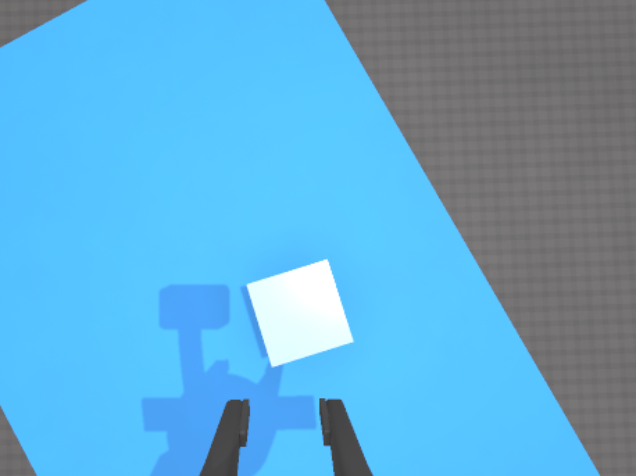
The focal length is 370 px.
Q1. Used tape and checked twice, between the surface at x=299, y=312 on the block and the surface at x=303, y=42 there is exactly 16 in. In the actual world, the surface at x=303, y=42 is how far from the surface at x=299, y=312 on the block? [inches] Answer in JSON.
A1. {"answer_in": 16}

